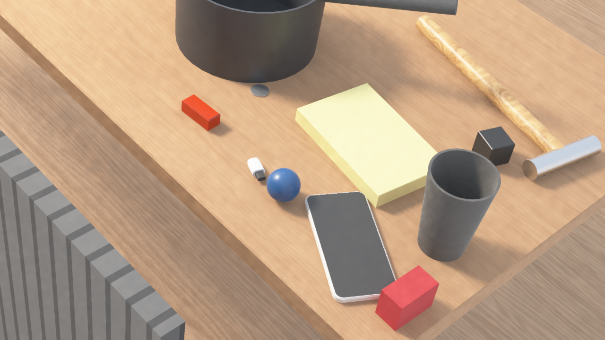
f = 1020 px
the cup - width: 7 centimeters
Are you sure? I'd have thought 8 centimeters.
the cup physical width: 7 centimeters
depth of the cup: 108 centimeters
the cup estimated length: 13 centimeters
